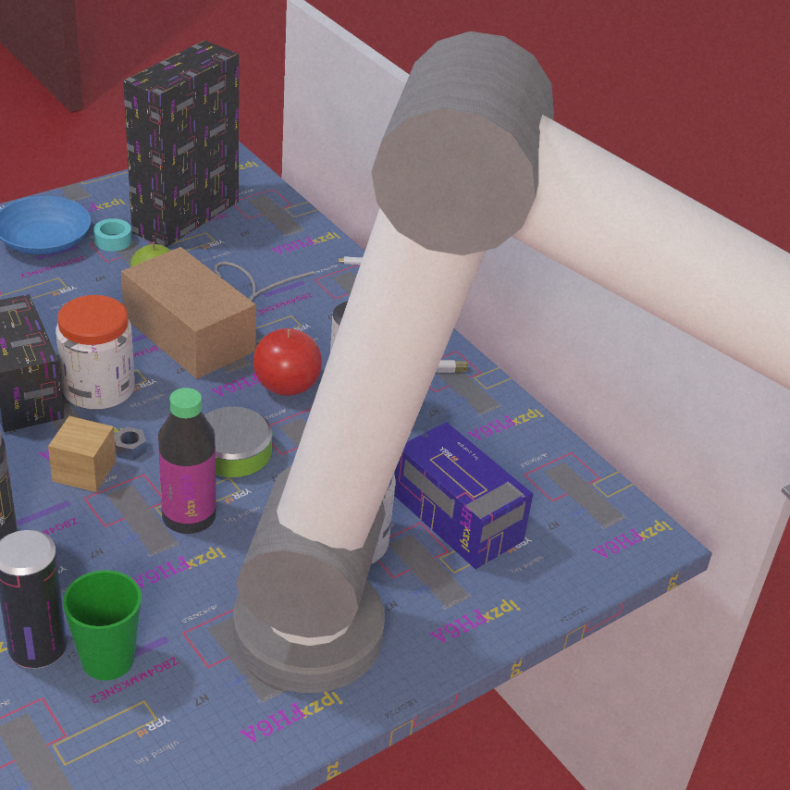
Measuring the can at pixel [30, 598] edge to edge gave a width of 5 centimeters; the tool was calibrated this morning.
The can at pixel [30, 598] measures 5 centimeters across.
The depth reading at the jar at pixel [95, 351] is 140 centimeters.
